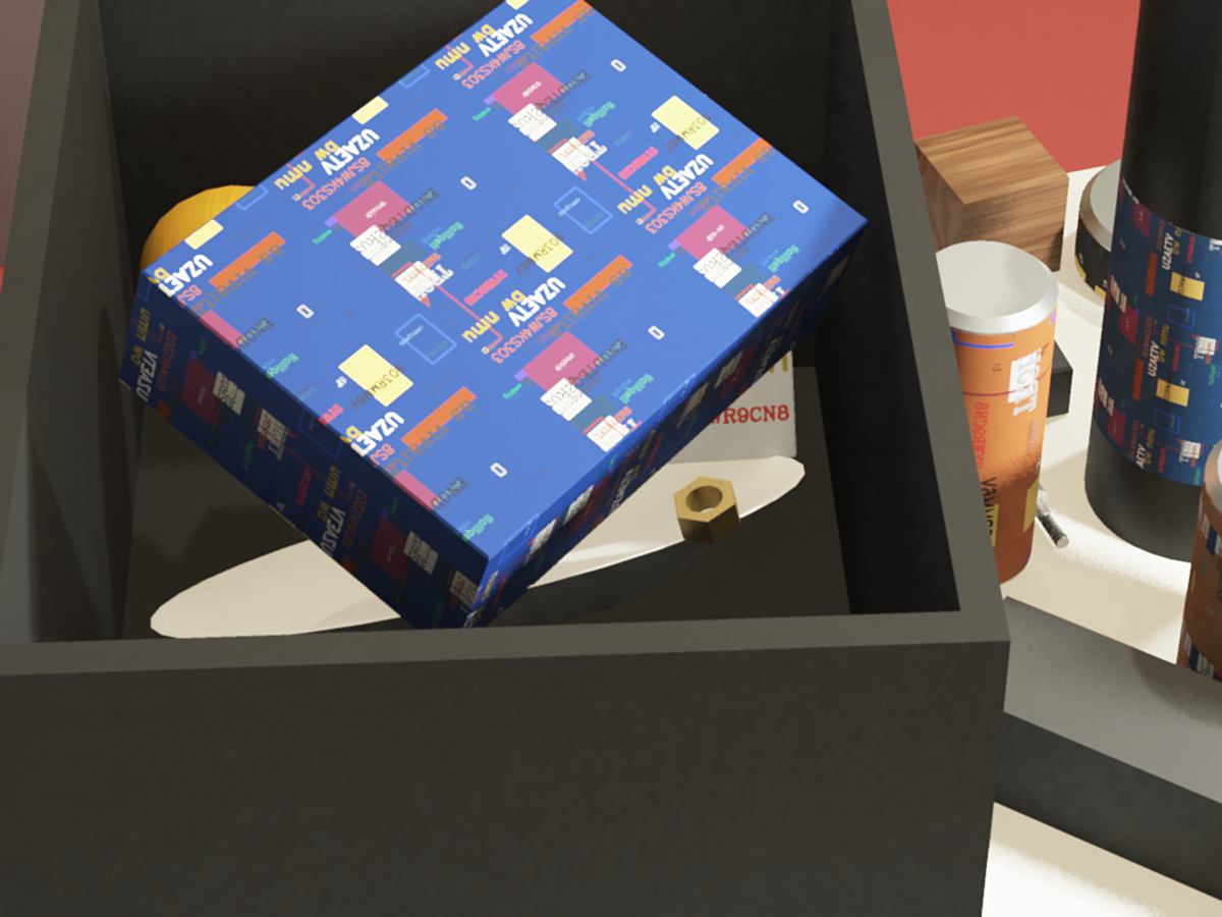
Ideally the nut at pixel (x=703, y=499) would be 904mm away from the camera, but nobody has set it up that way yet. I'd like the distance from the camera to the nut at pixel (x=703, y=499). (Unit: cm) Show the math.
True size ≈ 2.0 cm
Endpoints: (676, 516), (736, 504)
Size in pixels = √((736 - 676)² + (516 - 504)²) = 61 px
Focal length ≈ 3330 px
Distance = focal length × true size / size in pixels = 3330 × 2.0 / 61 = 109.2 cm
